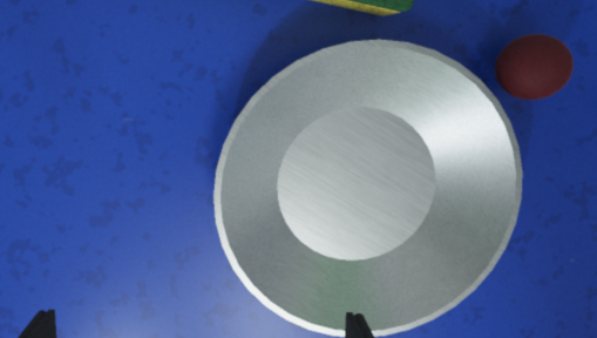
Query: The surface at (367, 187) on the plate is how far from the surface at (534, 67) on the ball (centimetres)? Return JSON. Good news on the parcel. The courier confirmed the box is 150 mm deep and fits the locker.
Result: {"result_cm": 9}
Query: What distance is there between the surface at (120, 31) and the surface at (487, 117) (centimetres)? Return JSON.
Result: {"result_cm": 17.7}
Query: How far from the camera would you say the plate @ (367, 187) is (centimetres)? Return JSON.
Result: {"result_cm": 23.9}
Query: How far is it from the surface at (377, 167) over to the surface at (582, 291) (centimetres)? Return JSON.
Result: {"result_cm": 13.8}
